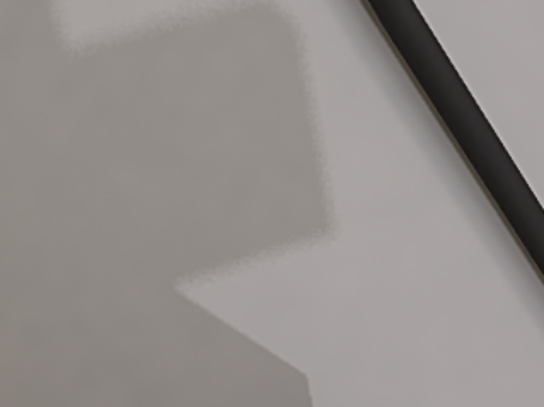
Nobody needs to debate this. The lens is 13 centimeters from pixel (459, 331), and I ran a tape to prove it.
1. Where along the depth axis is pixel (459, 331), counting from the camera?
13 centimeters.
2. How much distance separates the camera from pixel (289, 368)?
12.6 centimeters.
